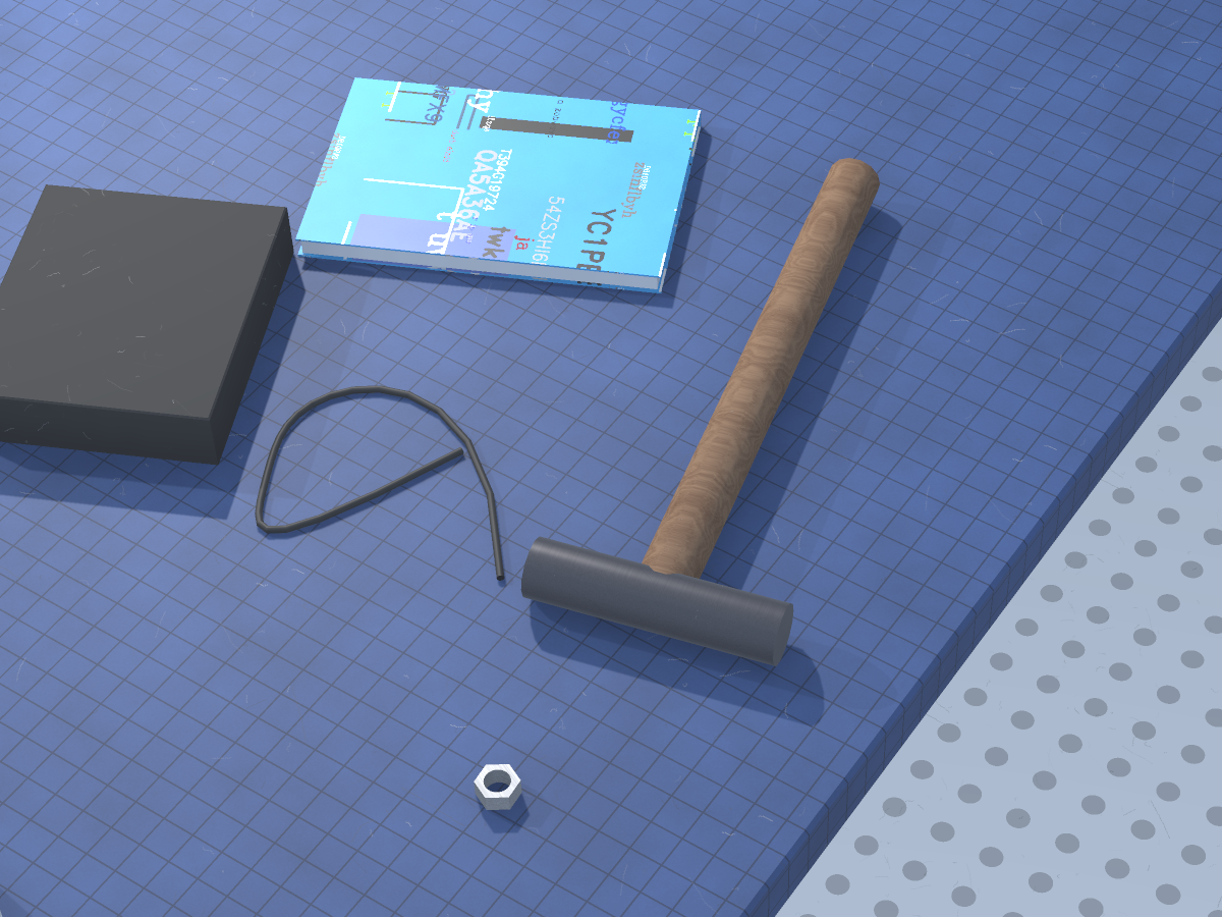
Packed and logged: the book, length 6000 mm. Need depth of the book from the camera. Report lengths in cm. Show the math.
6000 mm can't be right, so I'll go by the picture.
Real size ≈ 17.5 cm
Edge pixels: (322, 164), (682, 202)
Apparent size = sqrt((682 - 322)^2 + (202 - 164)^2) = 362 px
Focal length ≈ 2820 px
Distance = focal length * real size / apparent size = 2820 * 17.5 / 362 = 136.3 cm
